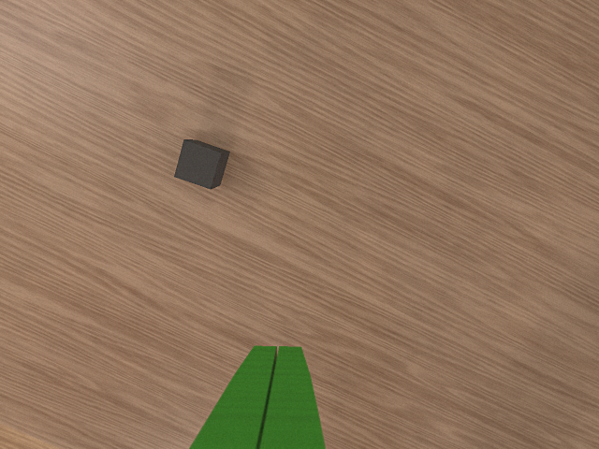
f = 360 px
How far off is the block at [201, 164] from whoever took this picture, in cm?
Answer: 22 cm.
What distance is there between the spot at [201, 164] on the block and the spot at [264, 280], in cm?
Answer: 9 cm.
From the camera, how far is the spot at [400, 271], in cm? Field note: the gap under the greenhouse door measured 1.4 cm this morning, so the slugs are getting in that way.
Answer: 25 cm.
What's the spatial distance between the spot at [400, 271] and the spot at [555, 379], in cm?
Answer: 14 cm.
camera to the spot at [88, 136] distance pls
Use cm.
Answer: 24 cm.
